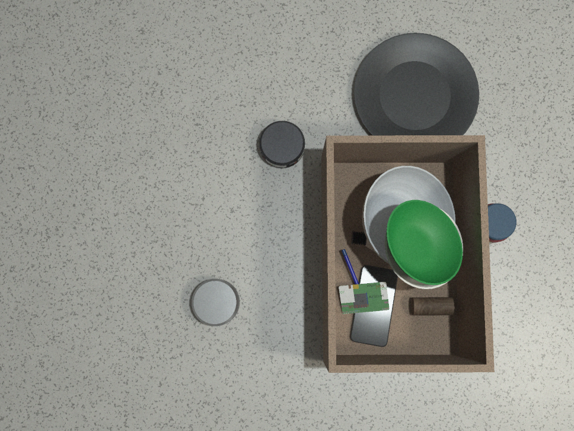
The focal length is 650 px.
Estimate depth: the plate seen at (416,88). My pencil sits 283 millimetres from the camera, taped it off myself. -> about 1246 millimetres
